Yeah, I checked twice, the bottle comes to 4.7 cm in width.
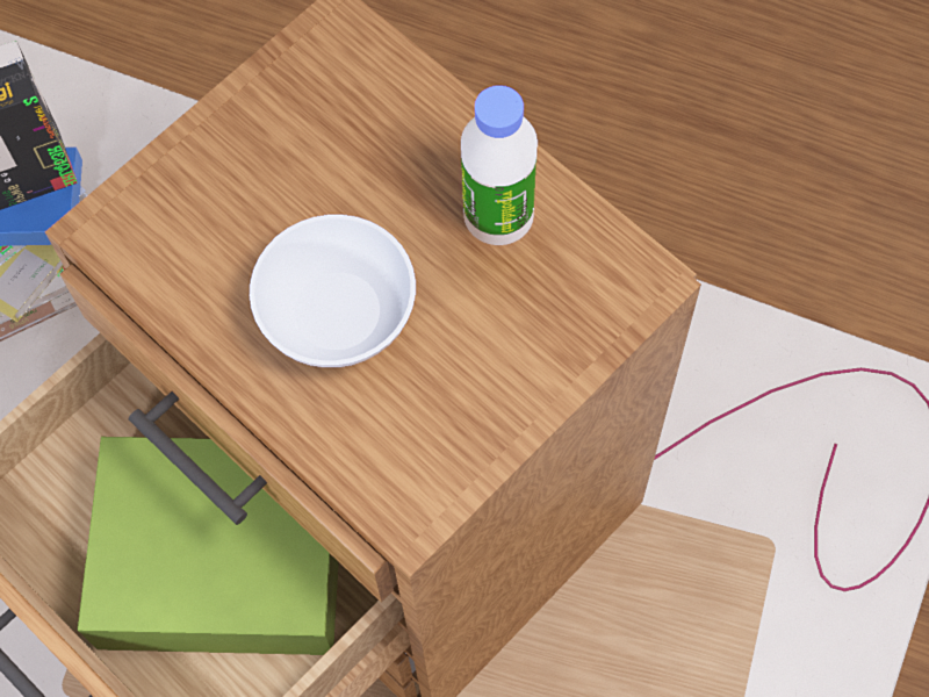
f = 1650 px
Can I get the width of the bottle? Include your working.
True size ≈ 4.7 cm (from the question)
So the width is 4.7 cm.
